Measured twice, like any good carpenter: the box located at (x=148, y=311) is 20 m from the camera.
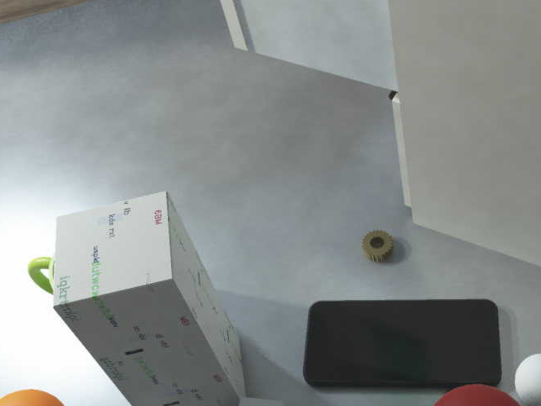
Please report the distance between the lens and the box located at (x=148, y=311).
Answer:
That 20 m doesn't fit this picture. I'd estimate 19.9 inches.
